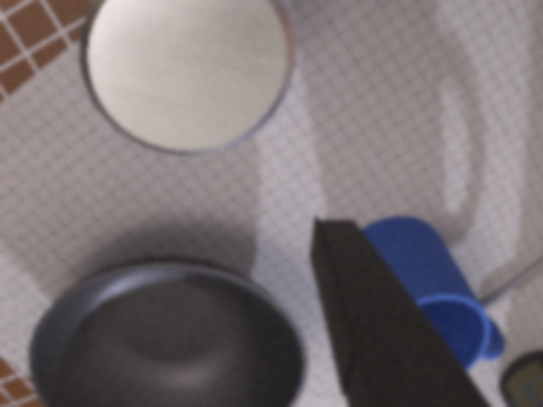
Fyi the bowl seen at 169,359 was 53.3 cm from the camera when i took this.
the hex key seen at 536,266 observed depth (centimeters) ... 53
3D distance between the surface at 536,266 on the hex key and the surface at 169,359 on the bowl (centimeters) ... 32.4
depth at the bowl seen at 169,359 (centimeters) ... 53.3
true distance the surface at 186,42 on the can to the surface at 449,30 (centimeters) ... 23.2
